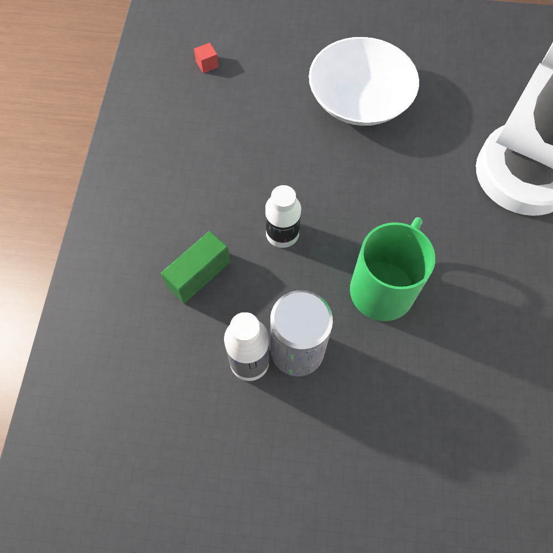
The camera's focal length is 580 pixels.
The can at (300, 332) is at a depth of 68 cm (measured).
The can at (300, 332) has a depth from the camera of 68 cm.
